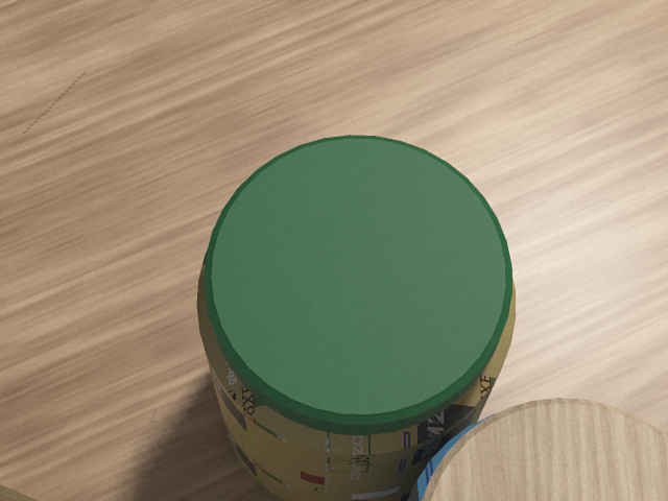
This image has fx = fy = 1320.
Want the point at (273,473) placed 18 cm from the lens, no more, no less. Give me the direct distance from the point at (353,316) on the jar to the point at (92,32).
around 20.9 cm
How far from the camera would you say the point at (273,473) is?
around 38.4 cm
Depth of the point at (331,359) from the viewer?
around 31.8 cm
